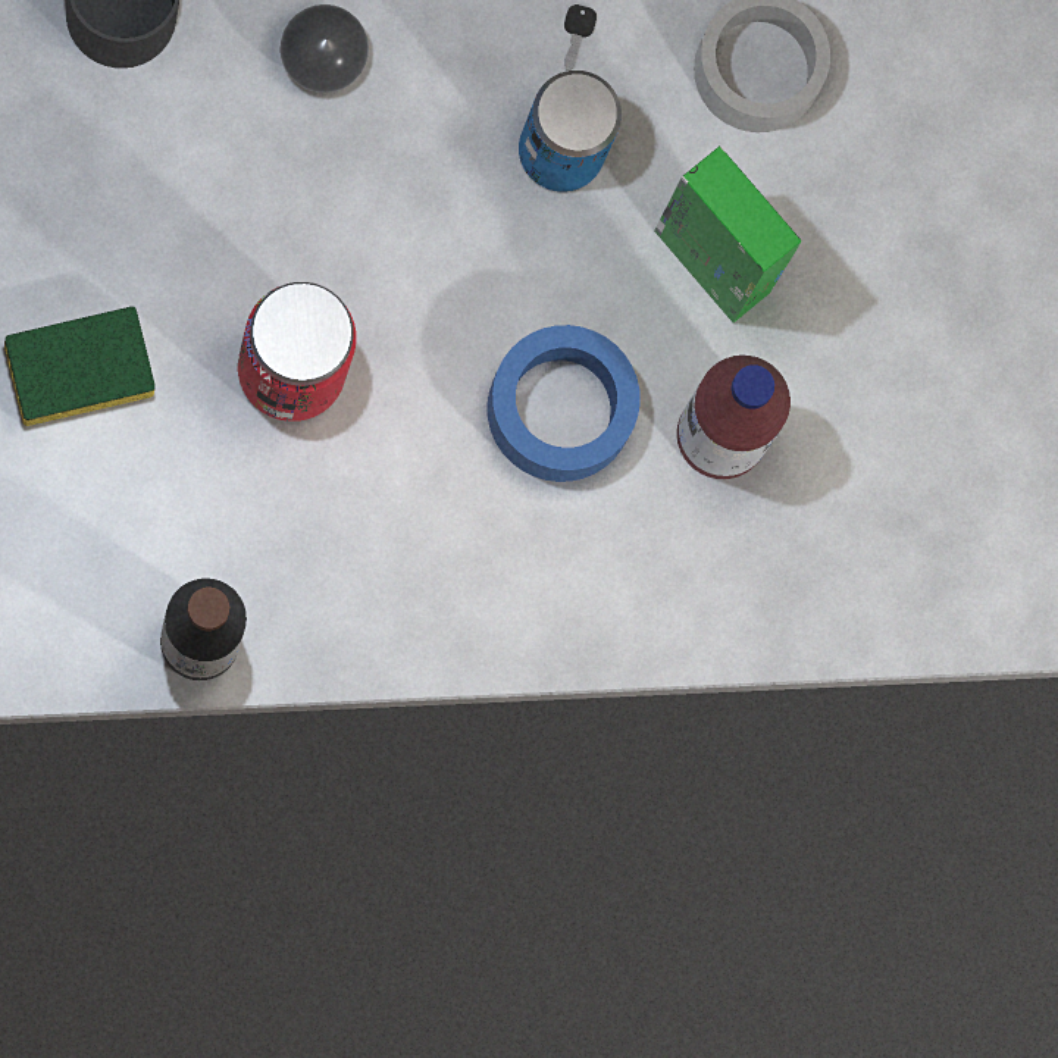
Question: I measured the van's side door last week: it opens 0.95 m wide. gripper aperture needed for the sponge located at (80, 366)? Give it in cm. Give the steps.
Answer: Depth ≈ 475.8 cm
Endpoints: (69, 320), (90, 410)
Size in the image = √((90 − 69)² + (410 − 320)²) = 92 px
Focal length ≈ 6380 px
Physical size = depth × size in the image ÷ focal length = 475.8 × 92 ÷ 6380 = 6.9 cm
